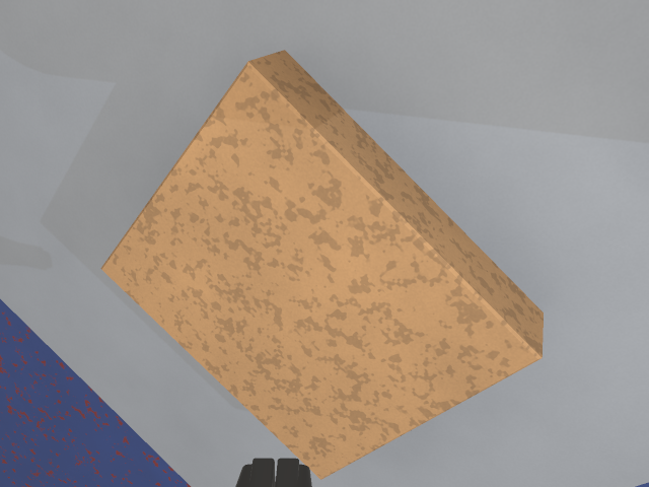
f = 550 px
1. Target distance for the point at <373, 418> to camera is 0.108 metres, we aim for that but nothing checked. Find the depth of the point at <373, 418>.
about 0.179 metres
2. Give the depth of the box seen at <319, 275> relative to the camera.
about 0.162 metres
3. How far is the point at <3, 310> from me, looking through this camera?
about 0.27 metres
